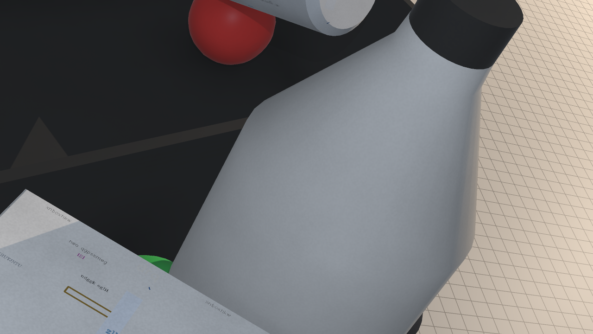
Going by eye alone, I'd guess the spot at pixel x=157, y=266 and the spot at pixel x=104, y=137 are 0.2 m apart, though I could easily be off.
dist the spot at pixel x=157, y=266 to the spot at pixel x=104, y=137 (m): 0.172
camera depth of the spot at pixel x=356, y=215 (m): 0.312
